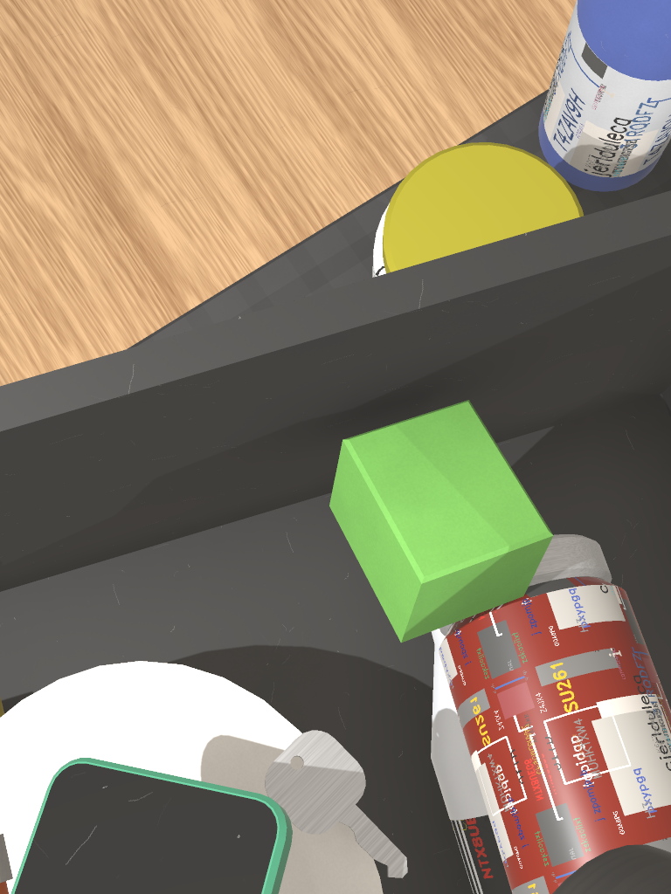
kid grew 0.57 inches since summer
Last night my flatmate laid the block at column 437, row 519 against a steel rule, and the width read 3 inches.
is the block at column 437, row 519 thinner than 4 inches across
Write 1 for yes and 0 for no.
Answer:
1
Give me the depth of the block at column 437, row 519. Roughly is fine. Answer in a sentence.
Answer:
The depth is 19 inches.
